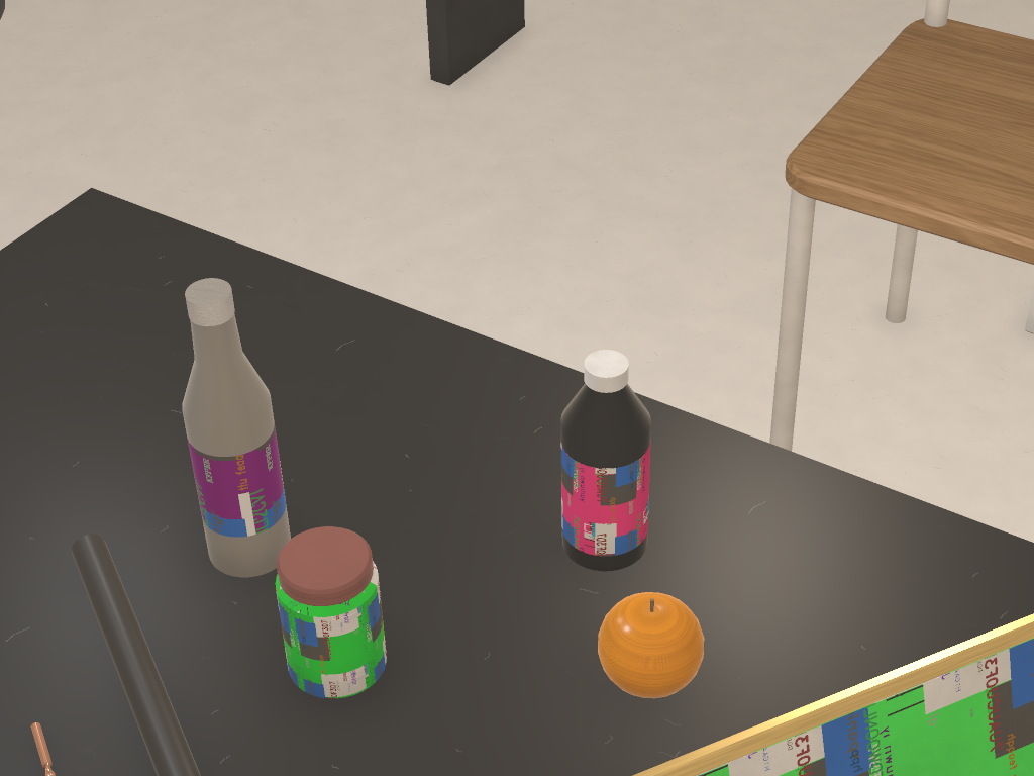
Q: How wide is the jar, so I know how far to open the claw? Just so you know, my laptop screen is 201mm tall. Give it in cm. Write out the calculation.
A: Depth ≈ 117.1 cm
Opposite edges: (280, 618), (381, 606)
Span in pixels = √((381 − 280)² + (618 − 606)²) = 102 px
Focal length ≈ 1810 px
True span = depth × span in pixels / focal length = 117.1 × 102 / 1810 = 6.6 cm
